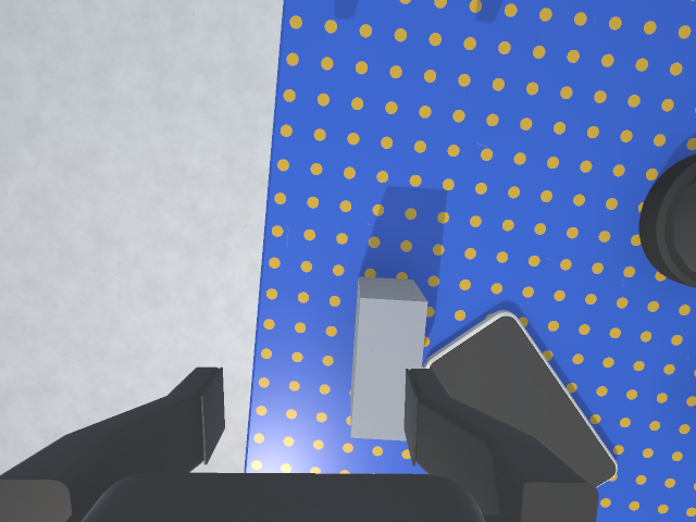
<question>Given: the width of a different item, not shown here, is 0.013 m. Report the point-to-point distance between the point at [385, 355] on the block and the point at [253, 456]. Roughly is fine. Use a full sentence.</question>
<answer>The Euclidean distance from the point at [385, 355] on the block to the point at [253, 456] measures 0.15 m.</answer>
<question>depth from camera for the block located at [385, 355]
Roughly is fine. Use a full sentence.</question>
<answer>The camera is separated from the block located at [385, 355] by 0.25 m.</answer>
